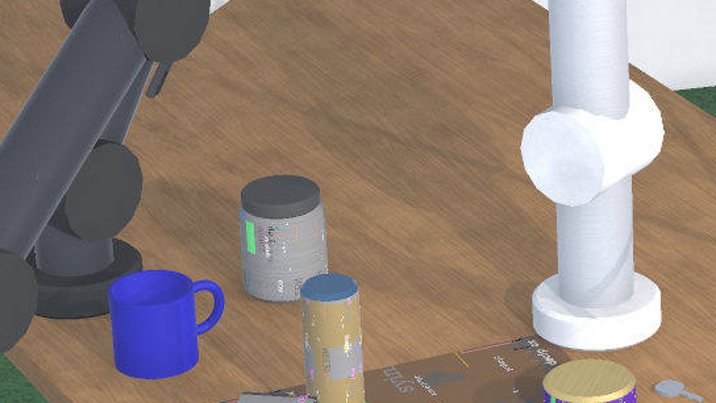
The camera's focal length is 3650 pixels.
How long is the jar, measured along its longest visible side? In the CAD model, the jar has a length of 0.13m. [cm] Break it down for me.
Physical size = 13.0 cm (given)
No estimate is needed, so the answer is 13.0 cm.
